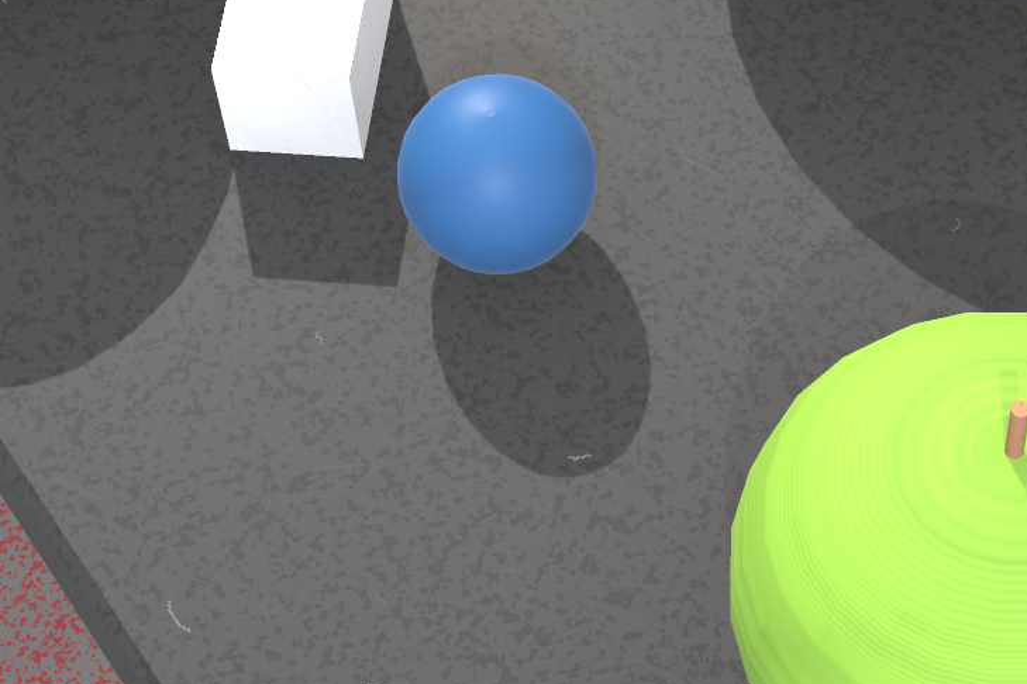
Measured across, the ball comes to 0.031 meters.
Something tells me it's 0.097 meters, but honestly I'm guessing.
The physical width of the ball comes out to 0.031 meters.
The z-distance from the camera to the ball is 0.451 meters.
